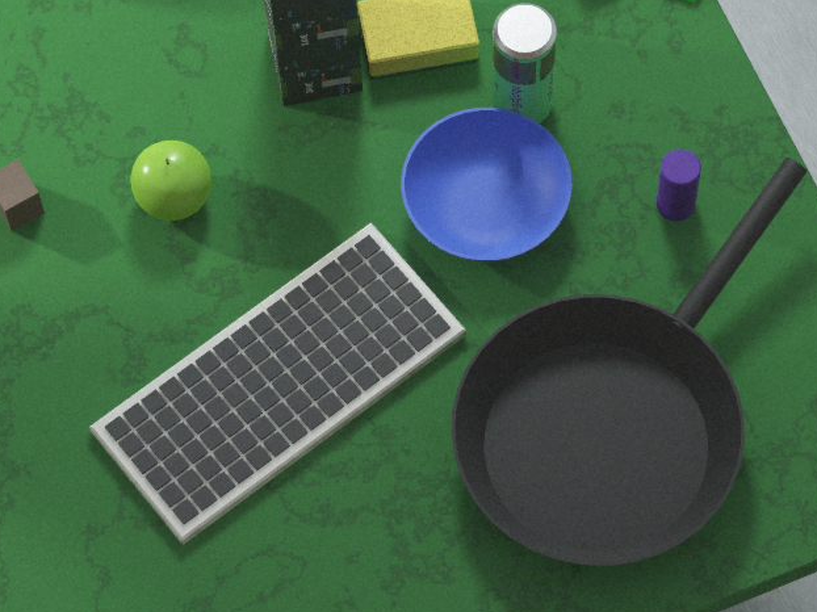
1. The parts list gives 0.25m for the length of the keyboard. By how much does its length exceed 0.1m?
0.15m.
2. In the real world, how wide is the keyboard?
~0.11m.
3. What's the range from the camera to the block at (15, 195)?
~2.25m.
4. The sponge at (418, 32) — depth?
~2.29m.
